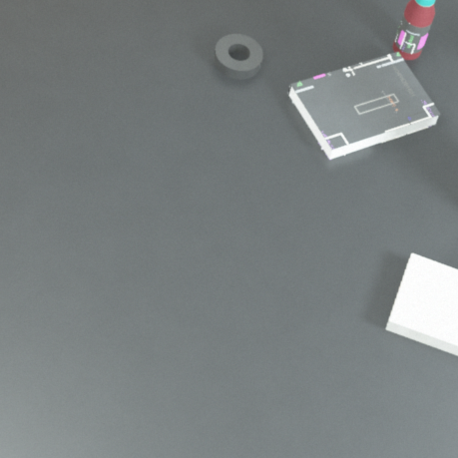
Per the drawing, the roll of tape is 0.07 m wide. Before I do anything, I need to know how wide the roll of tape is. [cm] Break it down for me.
Physical span ≈ 7.0 cm (from the question)
So the width is 7.0 cm.
